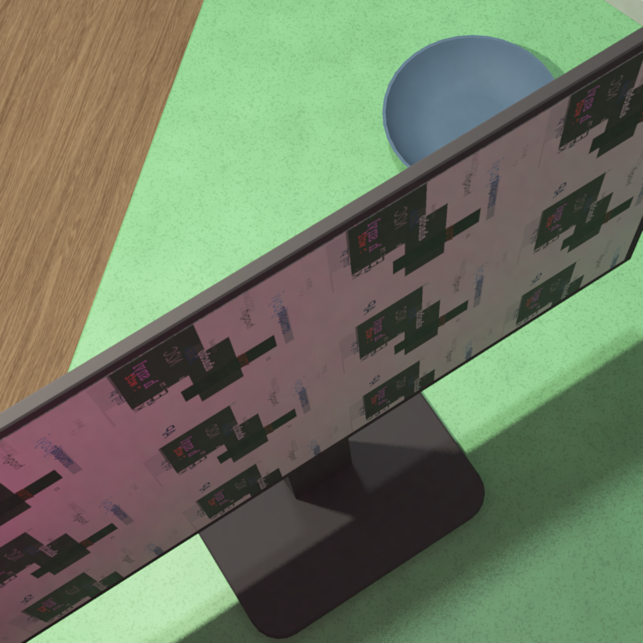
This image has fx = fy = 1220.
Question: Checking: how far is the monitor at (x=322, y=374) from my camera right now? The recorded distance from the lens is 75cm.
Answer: 75cm.

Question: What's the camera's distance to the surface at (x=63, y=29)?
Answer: Approximately 198.2cm.

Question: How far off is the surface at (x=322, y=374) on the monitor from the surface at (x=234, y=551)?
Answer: Approximately 30.5cm.

